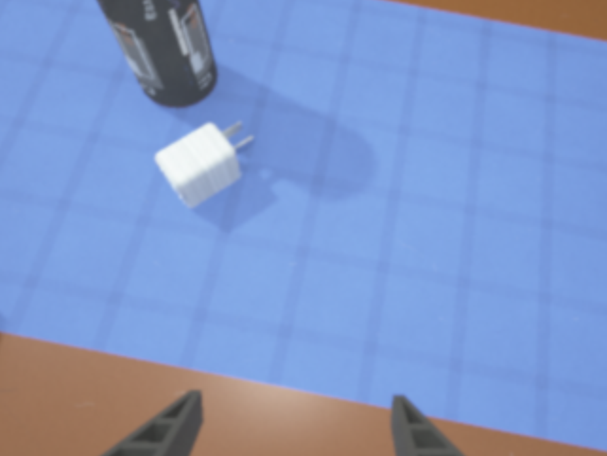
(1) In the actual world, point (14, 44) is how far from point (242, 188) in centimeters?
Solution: 19.8cm
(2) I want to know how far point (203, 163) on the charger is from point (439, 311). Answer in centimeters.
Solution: 16.3cm
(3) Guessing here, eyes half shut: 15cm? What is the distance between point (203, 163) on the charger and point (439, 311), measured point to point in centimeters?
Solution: 16.3cm
